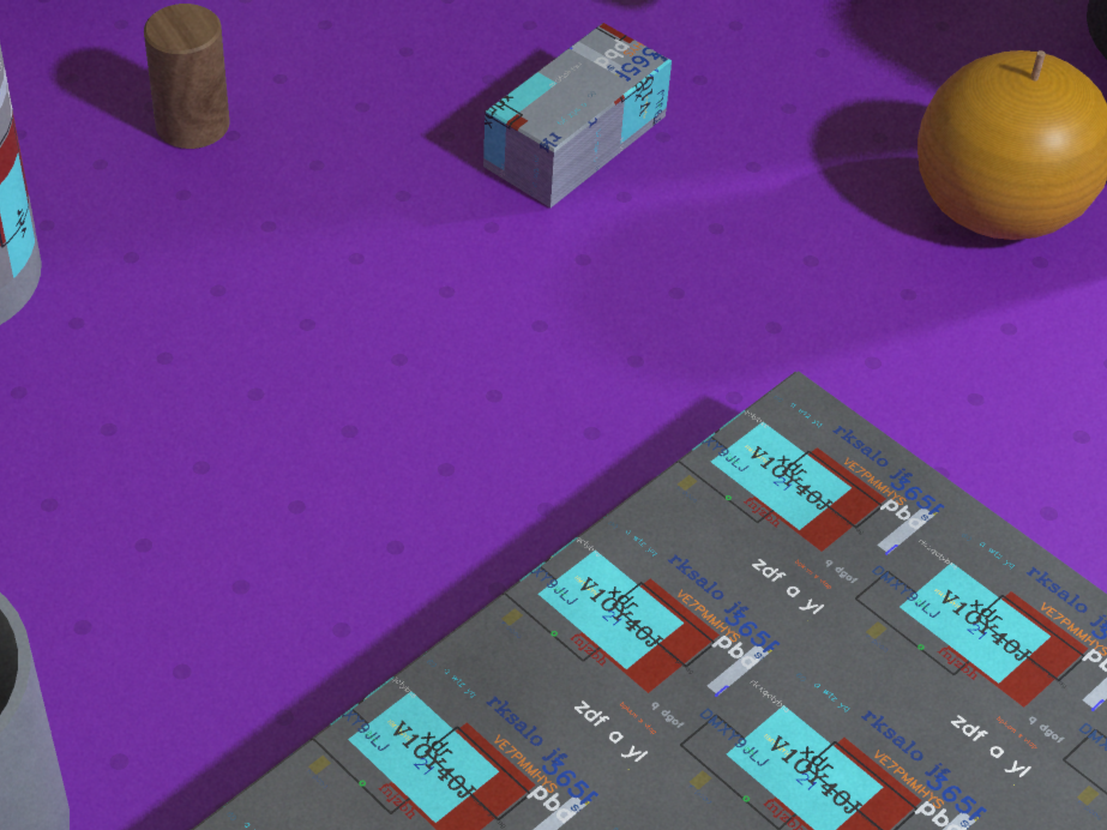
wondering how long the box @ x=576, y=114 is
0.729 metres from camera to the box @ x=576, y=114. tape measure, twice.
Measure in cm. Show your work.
Depth = 72.9 cm, as given
Endpoints: (497, 175), (654, 50)
Span in the image = √((654 − 497)² + (175 − 50)²) = 201 px
Focal length ≈ 2180 px
Physical span = depth × span in the image ÷ focal length = 72.9 × 201 ÷ 2180 = 6.7 cm
